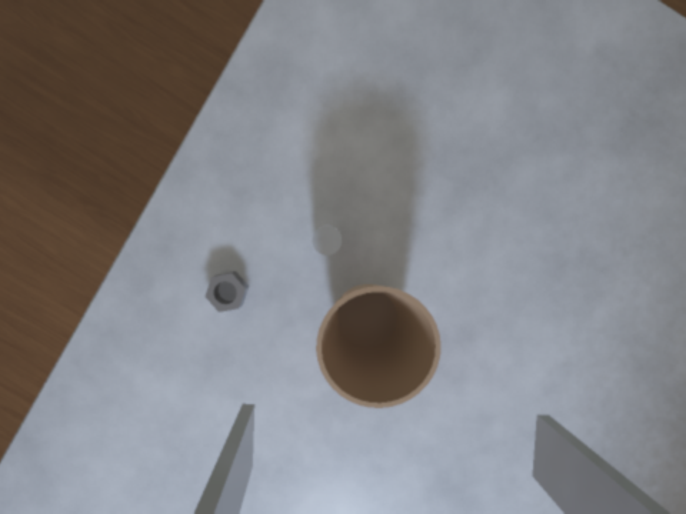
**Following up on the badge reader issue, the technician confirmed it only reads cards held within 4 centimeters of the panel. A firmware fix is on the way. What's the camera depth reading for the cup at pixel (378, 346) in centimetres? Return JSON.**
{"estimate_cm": 32}

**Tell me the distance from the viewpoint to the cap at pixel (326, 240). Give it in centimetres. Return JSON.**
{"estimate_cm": 29}

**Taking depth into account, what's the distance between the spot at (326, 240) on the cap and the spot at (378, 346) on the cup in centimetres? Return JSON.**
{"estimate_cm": 9}

